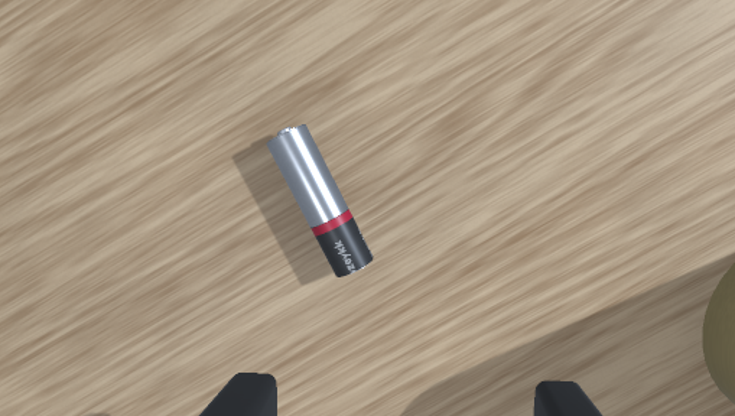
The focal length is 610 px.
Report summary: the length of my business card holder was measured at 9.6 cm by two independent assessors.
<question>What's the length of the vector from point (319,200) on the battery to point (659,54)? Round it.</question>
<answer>Somewhere around 12 cm.</answer>
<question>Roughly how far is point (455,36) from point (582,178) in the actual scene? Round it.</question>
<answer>The distance is about 6 cm.</answer>
